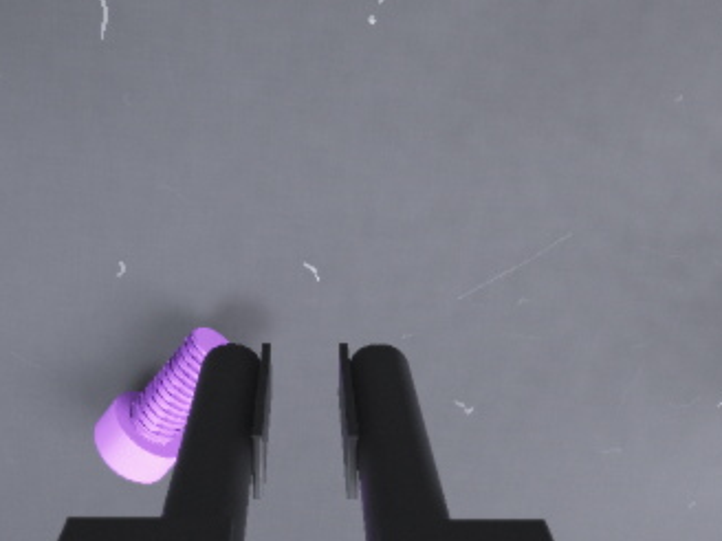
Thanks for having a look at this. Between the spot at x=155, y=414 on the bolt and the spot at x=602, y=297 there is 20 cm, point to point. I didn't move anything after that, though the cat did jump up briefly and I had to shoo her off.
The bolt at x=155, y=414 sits 32 cm from the camera.
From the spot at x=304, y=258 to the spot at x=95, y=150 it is 10 cm.
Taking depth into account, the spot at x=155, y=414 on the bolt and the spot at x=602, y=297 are 20 cm apart.
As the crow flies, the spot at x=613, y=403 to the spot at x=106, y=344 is 23 cm.
